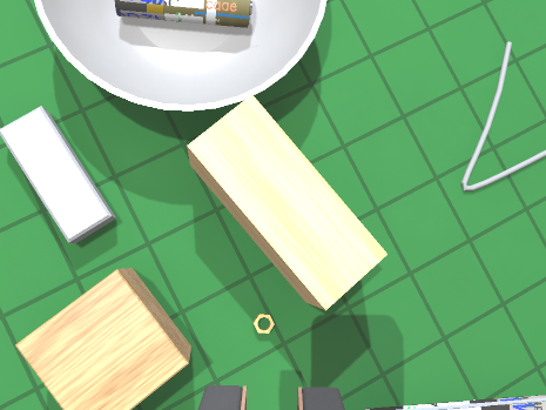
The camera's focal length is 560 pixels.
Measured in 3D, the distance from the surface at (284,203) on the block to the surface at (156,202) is 8 centimeters.
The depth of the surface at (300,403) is 13 centimeters.
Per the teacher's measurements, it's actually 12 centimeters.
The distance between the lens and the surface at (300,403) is 12 centimeters.
